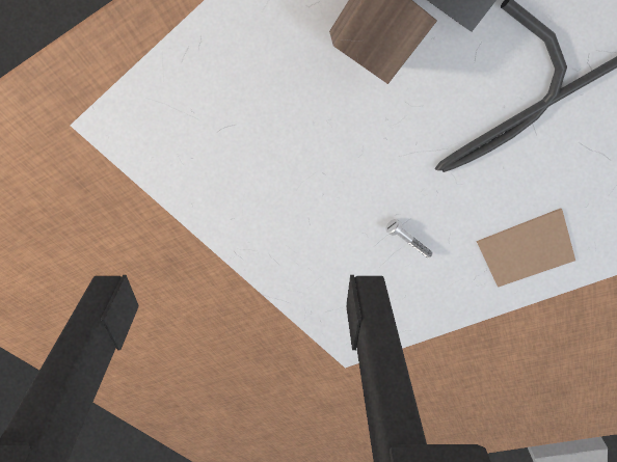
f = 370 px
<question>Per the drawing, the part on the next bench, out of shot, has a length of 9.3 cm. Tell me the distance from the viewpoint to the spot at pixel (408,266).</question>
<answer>39 cm</answer>
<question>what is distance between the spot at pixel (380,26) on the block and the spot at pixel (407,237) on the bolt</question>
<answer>19 cm</answer>
